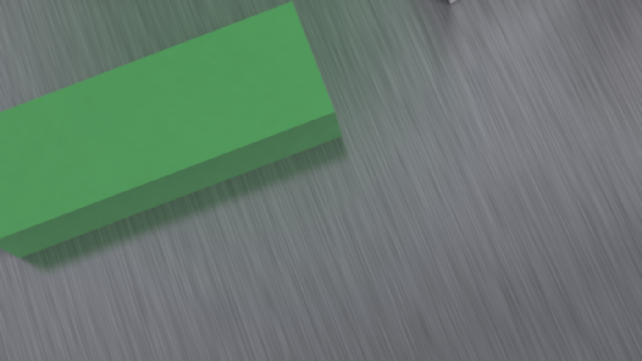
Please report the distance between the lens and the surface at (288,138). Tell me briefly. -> Roughly 41 cm.
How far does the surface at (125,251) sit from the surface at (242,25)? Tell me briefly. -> Approximately 10 cm.
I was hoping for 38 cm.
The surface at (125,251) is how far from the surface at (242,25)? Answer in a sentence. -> It comes to 10 cm.
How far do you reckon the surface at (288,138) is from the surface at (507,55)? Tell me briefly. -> About 10 cm.
